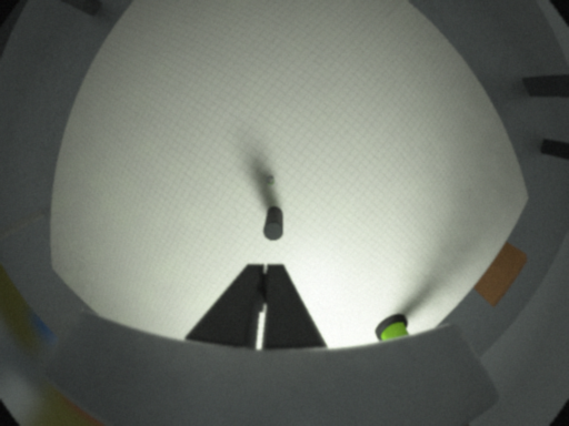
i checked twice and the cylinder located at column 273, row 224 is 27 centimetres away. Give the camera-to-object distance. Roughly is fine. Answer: 27 centimetres
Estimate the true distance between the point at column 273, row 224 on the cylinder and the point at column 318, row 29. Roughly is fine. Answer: About 32 centimetres
